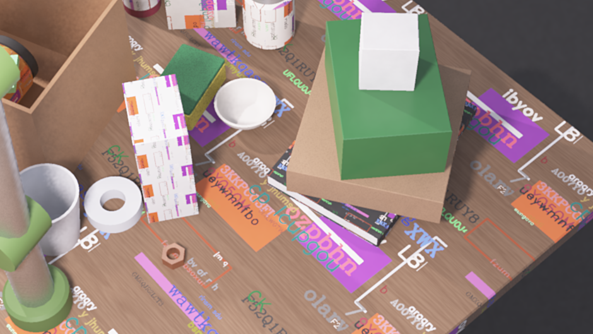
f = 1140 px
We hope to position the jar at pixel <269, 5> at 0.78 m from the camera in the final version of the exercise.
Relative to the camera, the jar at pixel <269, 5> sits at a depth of 1.48 m.
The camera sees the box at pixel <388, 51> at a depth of 1.26 m.
